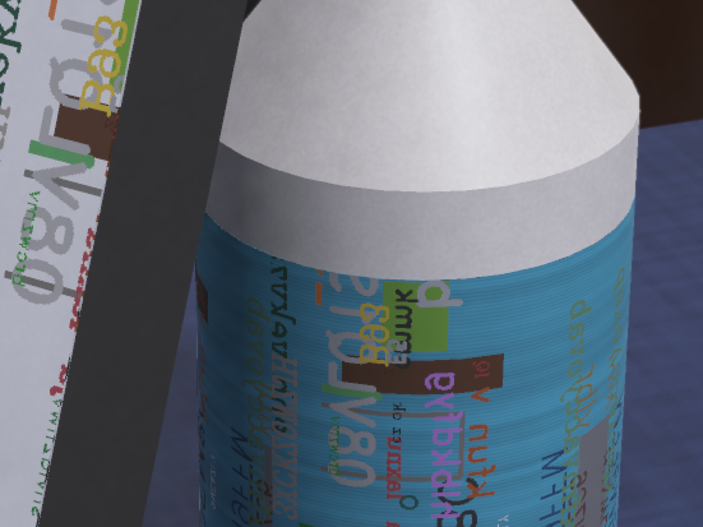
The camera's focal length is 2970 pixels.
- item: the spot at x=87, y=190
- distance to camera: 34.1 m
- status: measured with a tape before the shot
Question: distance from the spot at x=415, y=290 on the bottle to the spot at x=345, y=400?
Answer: roughly 2.1 centimetres

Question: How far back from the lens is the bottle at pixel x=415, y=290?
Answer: 42.1 centimetres from the camera.

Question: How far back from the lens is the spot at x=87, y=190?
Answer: About 34.1 centimetres, going by the photo. Is 34.1 m a typo?

